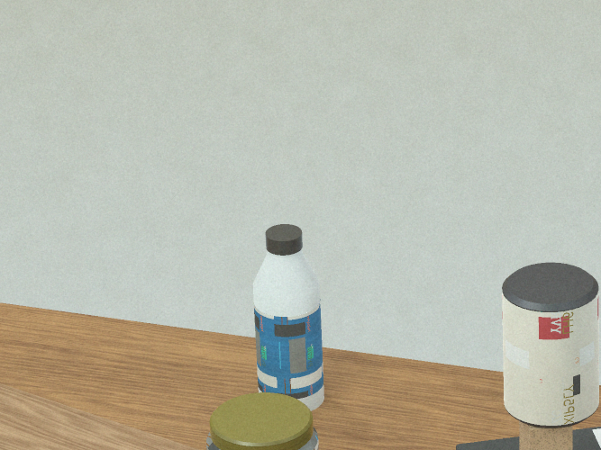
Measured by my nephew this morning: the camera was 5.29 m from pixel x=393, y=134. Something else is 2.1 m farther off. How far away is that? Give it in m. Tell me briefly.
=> That comes to 7.39 m.
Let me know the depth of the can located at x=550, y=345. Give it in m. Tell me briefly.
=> 3.06 m.
